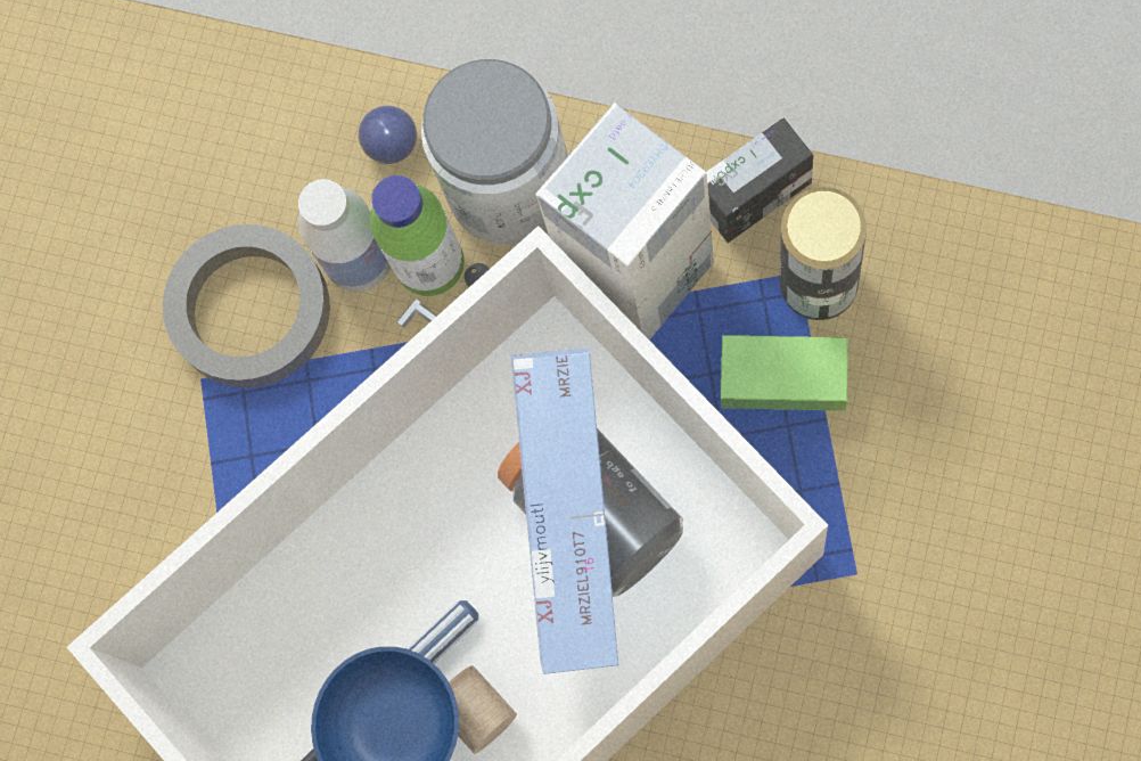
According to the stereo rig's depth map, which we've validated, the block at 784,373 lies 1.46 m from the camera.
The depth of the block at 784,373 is 1.46 m.
